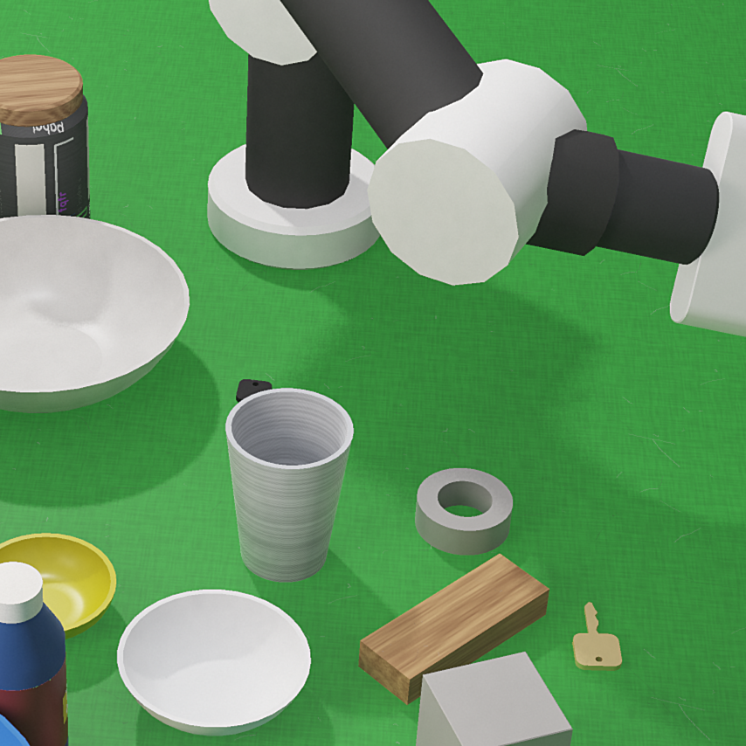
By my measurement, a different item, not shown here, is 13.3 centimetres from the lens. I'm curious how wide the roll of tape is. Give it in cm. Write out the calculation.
Depth: about 132.8 cm
Edges: (415, 505), (510, 517)
Apparent size = sqrt((510 - 415)^2 + (517 - 505)^2) = 96 px
Focal length: about 2300 px
Physical size = depth * apparent size / focal length = 132.8 * 96 / 2300 = 5.5 cm
